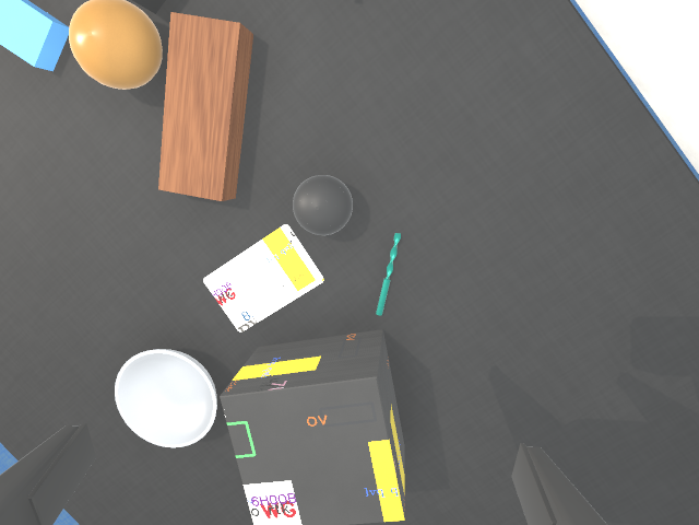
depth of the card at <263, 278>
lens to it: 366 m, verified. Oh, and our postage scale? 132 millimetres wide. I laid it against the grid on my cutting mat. That 366 m doesn't fit this picture. I'd estimate 366 millimetres.
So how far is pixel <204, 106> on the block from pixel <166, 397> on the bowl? They're about 244 millimetres apart.
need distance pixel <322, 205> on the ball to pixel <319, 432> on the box About 148 millimetres, straight-line.
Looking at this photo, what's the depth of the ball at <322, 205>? I'd say 306 millimetres.
